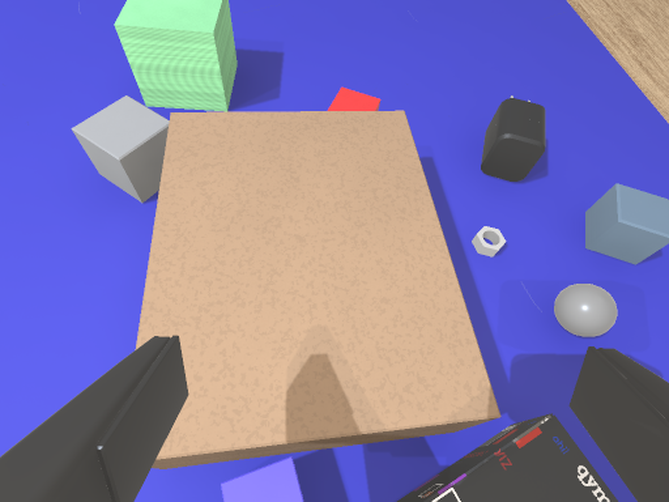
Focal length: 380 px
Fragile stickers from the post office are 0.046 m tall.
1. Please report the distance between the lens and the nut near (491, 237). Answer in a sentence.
The range from the camera to the nut near (491, 237) is 0.243 m.
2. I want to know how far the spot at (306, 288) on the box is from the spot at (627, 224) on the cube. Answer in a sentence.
The segment joining the spot at (306, 288) on the box and the spot at (627, 224) on the cube has a length of 0.195 m.
